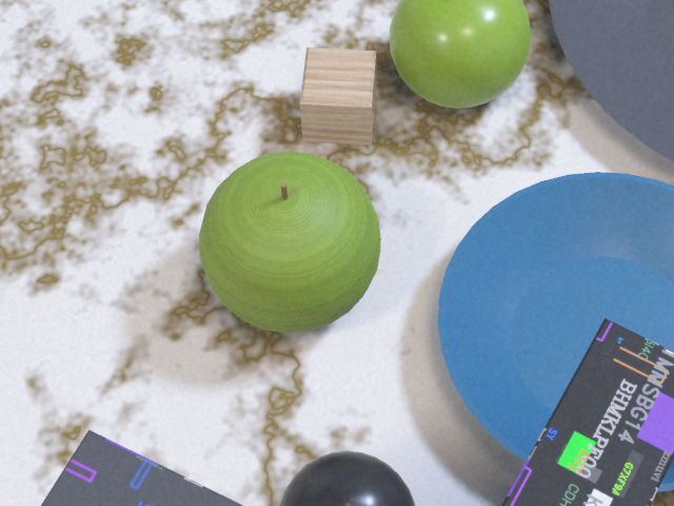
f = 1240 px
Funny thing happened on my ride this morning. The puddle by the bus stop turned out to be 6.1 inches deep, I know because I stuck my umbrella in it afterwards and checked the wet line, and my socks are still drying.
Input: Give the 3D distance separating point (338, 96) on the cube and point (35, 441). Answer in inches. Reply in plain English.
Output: I'd say 8.5 inches.
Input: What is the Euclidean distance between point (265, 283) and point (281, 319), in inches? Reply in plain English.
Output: ~0.9 inches
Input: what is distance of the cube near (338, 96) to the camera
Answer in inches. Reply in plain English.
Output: Depth: 23.7 inches.
